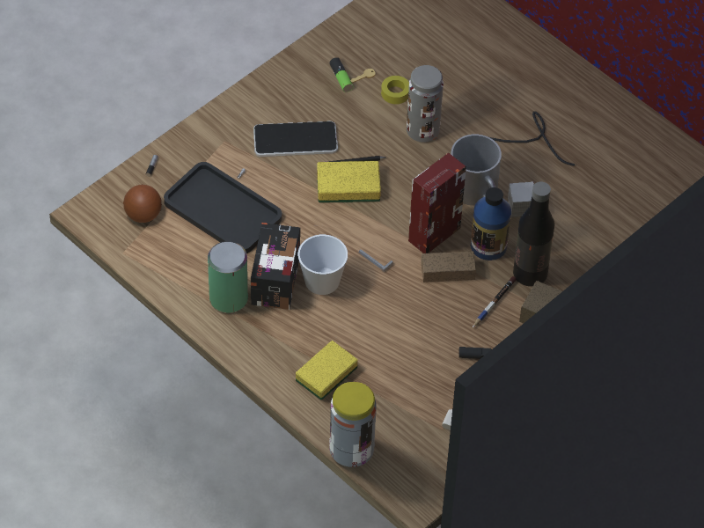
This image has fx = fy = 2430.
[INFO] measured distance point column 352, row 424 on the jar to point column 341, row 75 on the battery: 3 ft
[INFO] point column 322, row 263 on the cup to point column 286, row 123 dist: 1 ft
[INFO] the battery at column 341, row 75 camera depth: 15 ft
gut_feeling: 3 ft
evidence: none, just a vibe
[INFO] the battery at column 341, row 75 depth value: 15 ft
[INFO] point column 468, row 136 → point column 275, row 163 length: 1 ft
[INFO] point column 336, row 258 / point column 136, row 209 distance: 1 ft
